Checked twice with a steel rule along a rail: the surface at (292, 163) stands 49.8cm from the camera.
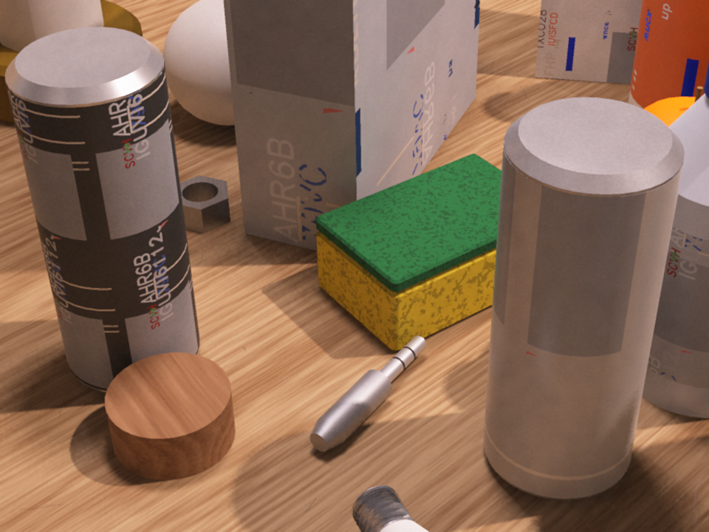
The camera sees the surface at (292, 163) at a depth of 49.8cm.
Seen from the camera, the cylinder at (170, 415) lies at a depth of 40.9cm.
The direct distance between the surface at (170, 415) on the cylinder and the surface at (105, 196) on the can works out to 8.1cm.
